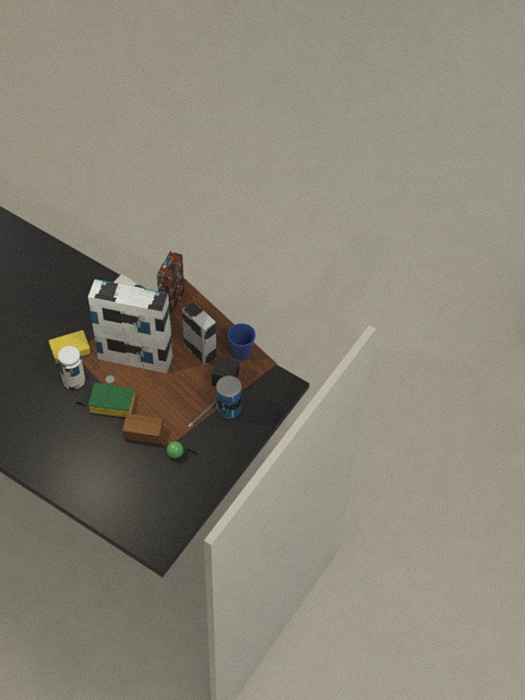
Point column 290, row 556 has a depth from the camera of 3.64 m.
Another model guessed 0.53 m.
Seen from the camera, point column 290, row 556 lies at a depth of 3.64 m.
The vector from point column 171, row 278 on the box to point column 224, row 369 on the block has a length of 0.3 m.
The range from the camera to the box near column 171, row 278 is 3.56 m.
